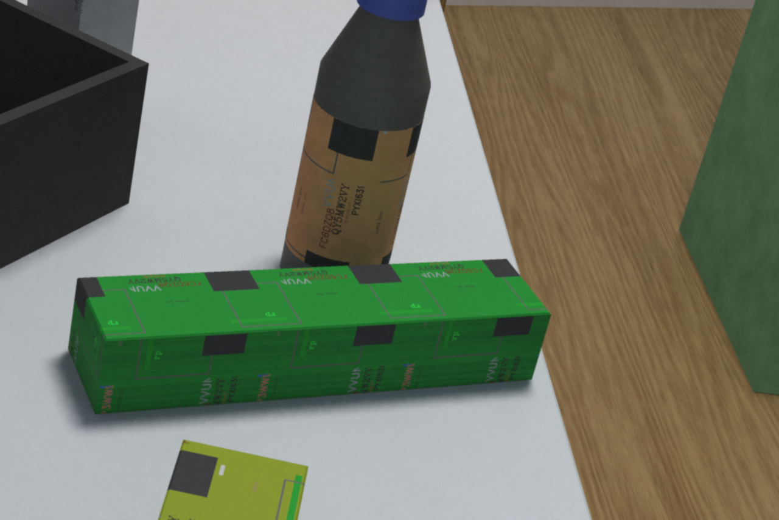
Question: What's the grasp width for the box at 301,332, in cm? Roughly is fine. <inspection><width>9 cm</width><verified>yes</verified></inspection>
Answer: 9 cm

